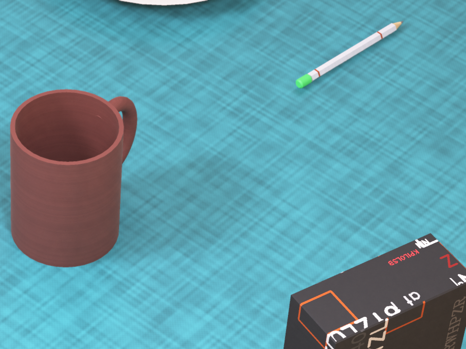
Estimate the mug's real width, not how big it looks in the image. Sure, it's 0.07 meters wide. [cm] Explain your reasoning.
Real size = 7.0 cm, as given
Answer: 7.0 cm
